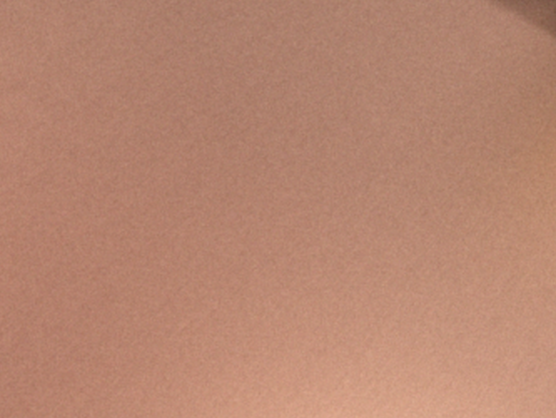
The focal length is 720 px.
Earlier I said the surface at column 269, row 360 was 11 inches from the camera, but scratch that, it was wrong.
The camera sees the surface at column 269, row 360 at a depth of 6.9 inches.
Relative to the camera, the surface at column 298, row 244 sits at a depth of 7.9 inches.
